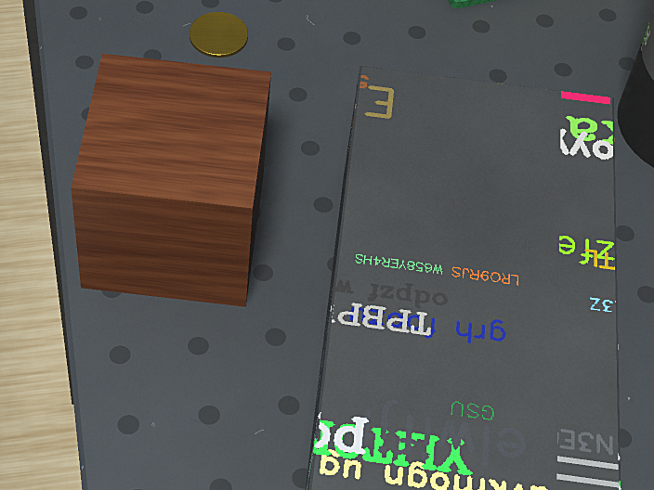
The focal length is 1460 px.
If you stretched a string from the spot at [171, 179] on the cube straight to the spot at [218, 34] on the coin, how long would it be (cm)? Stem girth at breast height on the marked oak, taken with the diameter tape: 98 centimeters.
13.9 centimeters
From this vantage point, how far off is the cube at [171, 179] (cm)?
49.7 centimeters
